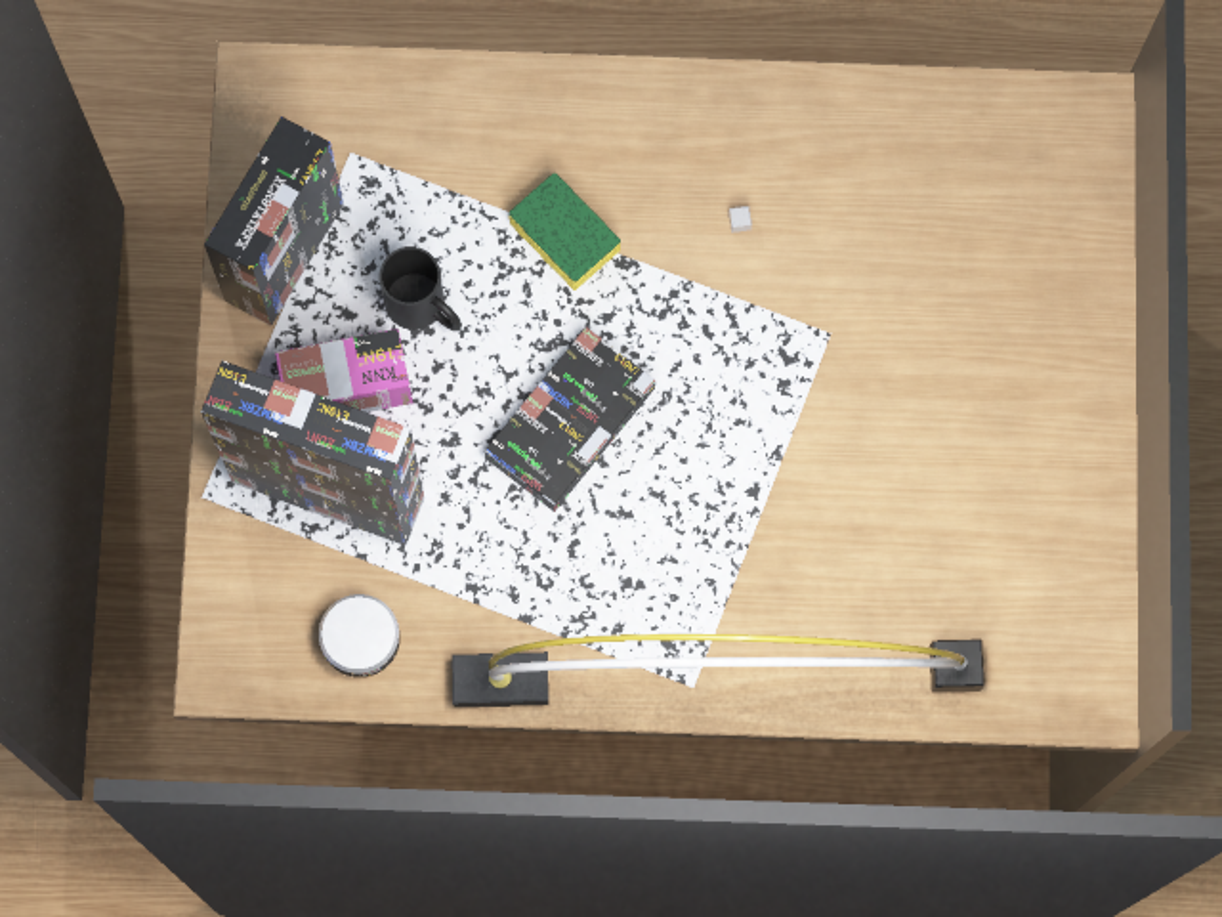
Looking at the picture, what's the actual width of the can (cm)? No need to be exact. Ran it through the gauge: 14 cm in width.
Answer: The width of the can is 14 cm.
